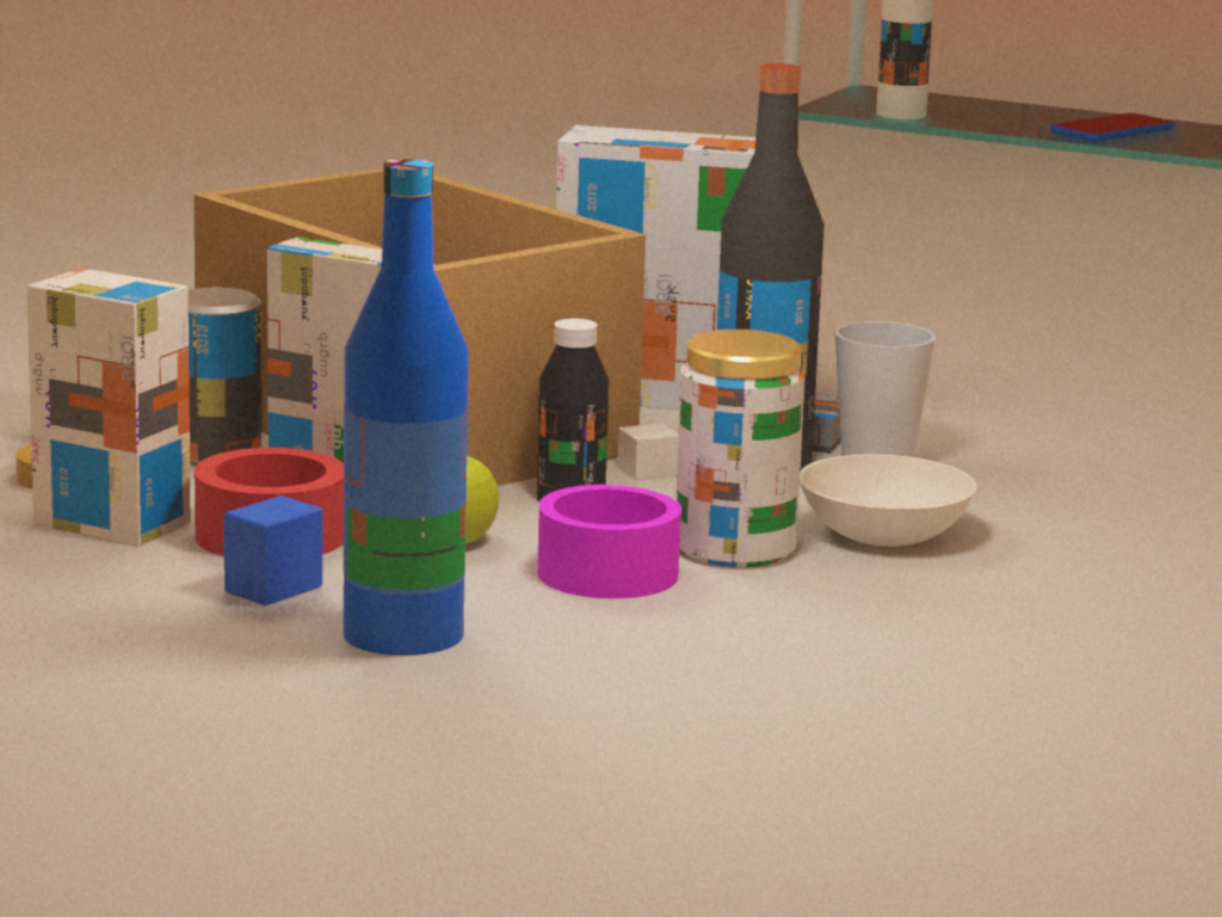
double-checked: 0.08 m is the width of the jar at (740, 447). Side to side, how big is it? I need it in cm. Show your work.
True span = 8.0 cm, as given
There's nothing to calculate: the width is 8.0 cm.
